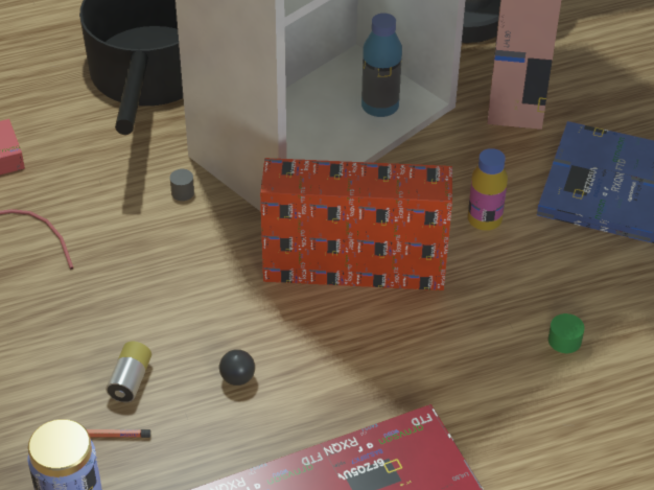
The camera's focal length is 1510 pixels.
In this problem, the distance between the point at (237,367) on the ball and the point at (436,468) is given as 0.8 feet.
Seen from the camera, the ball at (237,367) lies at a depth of 5.2 feet.
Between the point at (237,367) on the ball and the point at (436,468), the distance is 0.8 feet.
